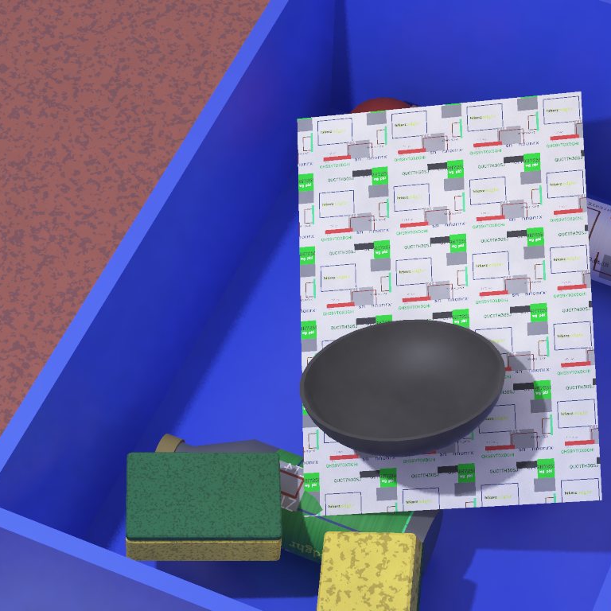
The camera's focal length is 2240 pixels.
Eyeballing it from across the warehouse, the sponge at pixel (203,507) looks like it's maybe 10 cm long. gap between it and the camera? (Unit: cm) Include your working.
Real size ≈ 10.6 cm
Endpoints: (126, 506), (281, 506)
Apparent size = 281 − 126 = 155 px
Depth = focal length × real size / apparent size = 2240 × 10.6 / 155 = 153.2 cm
